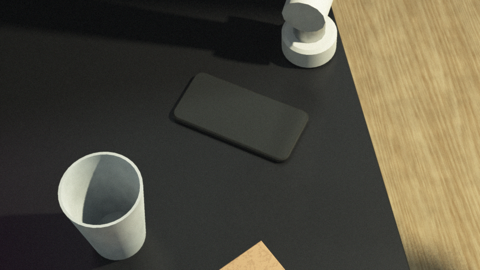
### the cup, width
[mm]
~83 millimetres

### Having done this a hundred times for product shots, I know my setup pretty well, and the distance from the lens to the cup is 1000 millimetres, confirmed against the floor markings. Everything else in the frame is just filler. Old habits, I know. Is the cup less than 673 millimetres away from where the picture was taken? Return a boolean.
False

